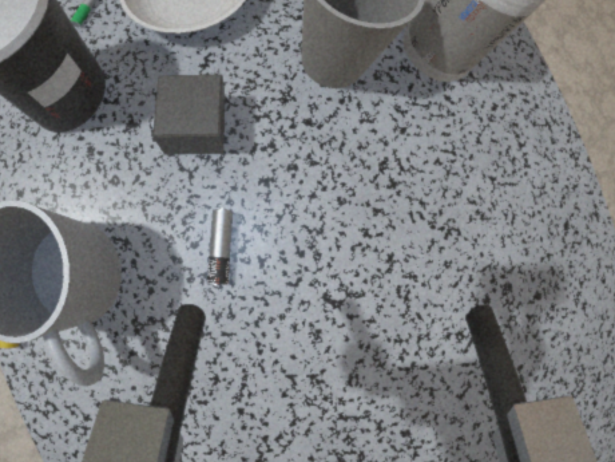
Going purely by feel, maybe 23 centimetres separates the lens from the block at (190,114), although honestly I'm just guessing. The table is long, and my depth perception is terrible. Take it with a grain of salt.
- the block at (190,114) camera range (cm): 25.3
